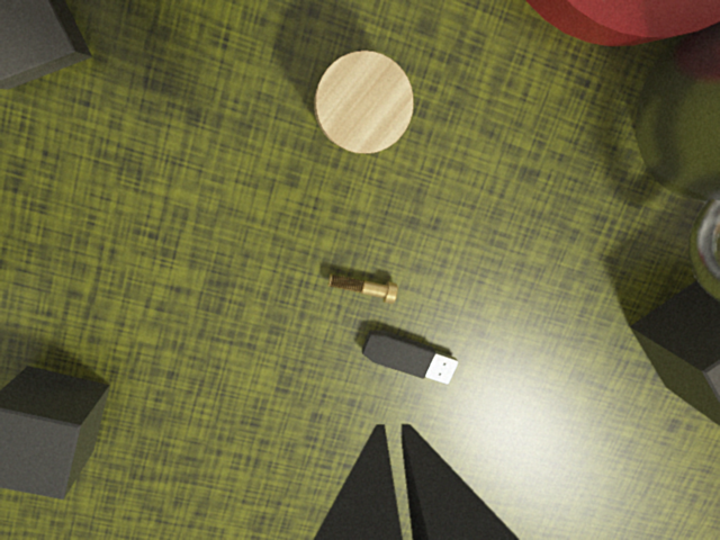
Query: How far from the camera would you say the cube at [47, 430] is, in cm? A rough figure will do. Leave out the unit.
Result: 20
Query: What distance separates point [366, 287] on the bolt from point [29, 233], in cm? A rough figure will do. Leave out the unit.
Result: 14
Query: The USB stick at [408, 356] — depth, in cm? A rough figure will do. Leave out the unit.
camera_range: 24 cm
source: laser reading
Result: 24
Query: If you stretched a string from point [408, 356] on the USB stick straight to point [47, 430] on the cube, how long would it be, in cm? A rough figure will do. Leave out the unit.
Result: 15
